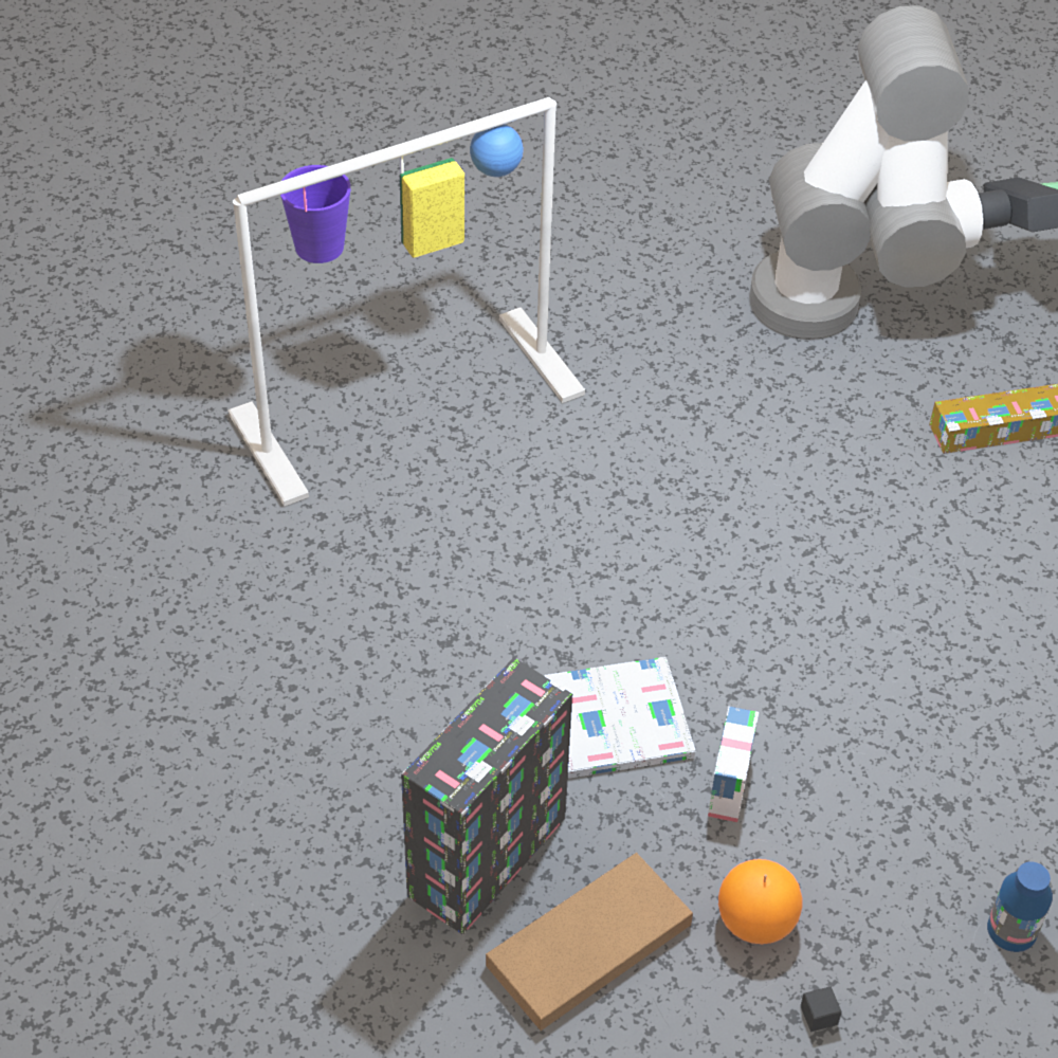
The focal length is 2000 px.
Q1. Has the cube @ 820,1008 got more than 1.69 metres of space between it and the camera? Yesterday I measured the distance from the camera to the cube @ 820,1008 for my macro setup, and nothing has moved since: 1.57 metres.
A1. No.

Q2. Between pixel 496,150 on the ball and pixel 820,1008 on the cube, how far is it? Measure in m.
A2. 0.8 metres.

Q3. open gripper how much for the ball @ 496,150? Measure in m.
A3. 0.05 metres.

